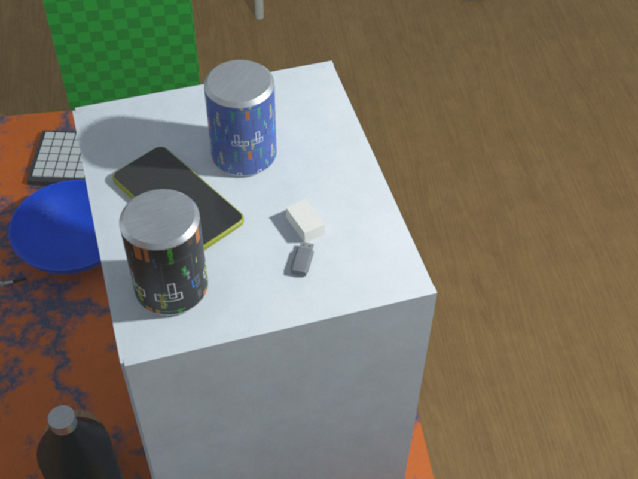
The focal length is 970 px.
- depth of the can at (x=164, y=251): 87.8 cm
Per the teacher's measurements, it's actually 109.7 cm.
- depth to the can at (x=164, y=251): 109.7 cm
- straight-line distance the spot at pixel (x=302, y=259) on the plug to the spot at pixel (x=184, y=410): 25.1 cm
